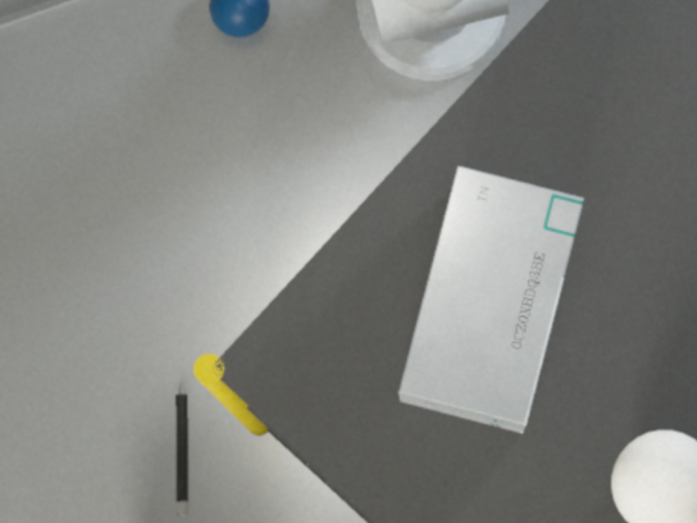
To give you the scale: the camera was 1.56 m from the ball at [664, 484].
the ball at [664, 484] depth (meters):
1.56
